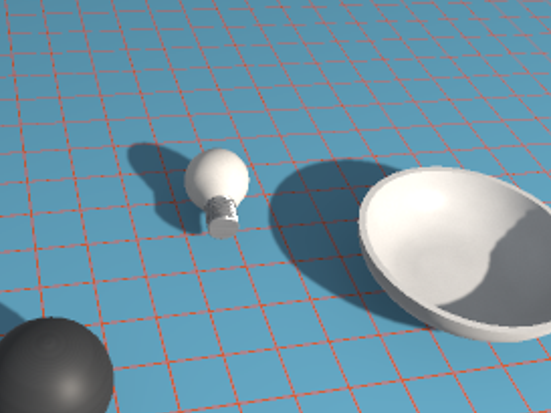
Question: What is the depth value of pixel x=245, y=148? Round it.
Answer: 39 centimetres

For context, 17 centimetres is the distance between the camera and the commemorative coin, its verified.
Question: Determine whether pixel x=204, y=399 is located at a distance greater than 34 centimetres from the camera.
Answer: no

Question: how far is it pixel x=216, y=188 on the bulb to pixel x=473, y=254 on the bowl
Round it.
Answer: 12 centimetres

